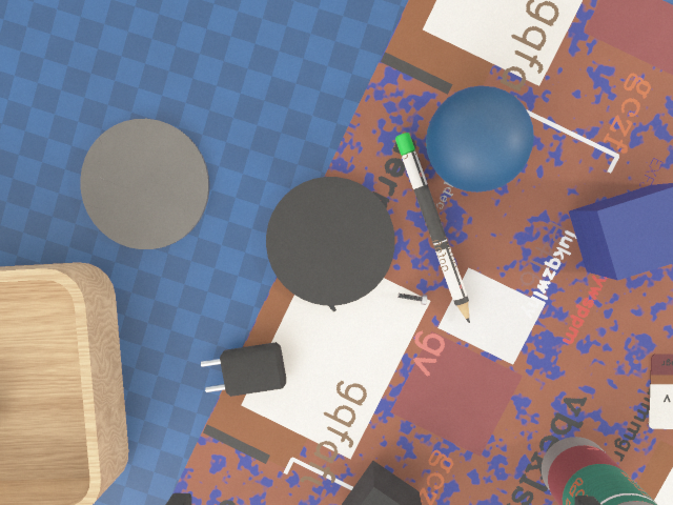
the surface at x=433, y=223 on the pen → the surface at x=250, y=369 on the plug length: 16.4 cm
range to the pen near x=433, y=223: 39.3 cm
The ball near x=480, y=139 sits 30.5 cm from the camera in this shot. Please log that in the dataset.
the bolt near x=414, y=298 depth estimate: 36.9 cm
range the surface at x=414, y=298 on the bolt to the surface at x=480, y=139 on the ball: 11.4 cm
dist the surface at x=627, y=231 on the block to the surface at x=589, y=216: 2.3 cm
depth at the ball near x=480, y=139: 30.5 cm
